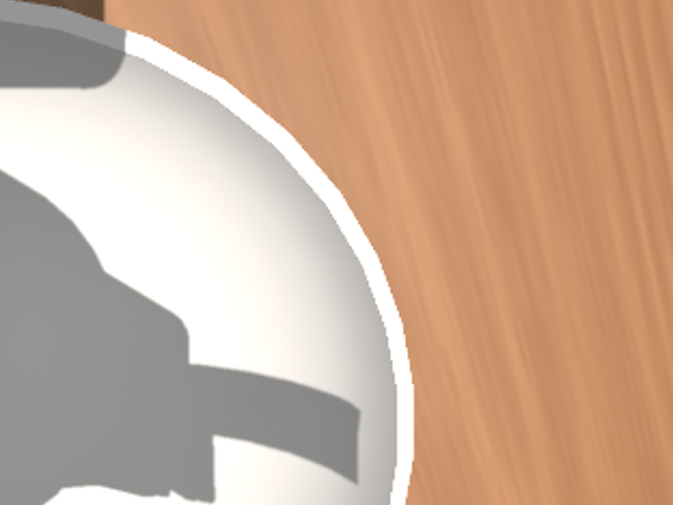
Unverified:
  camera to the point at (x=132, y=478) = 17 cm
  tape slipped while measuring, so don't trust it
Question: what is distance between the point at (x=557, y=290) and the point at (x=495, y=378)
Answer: Somewhere around 2.7 cm.

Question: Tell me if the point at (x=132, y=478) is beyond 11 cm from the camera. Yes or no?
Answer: Yes.

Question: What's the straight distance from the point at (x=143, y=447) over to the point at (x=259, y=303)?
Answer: The distance is about 4.4 cm.

